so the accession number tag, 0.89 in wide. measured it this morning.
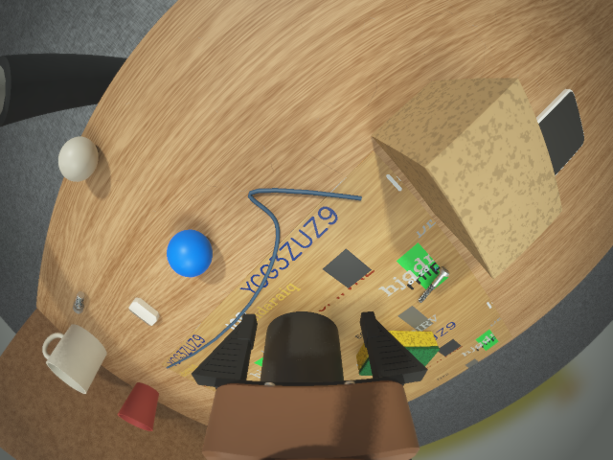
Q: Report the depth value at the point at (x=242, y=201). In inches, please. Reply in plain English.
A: Maybe 7.8 in.
